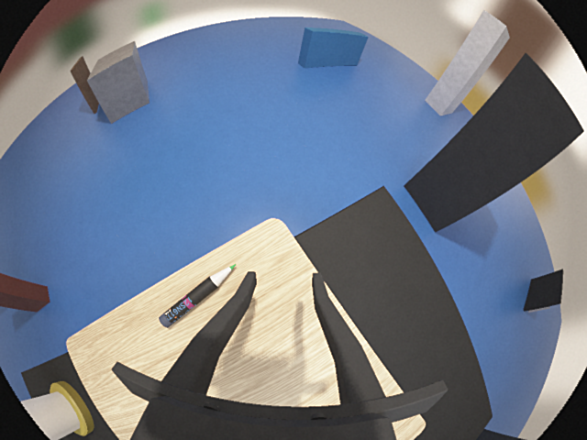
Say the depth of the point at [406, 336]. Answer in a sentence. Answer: The point at [406, 336] is at a depth of 19.6 centimetres.
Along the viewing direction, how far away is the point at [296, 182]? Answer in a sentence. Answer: The point at [296, 182] sits 115.3 centimetres from the camera.
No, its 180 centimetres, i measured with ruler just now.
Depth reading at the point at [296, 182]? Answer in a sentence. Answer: The z-distance from the camera to the point at [296, 182] is 180 centimetres.
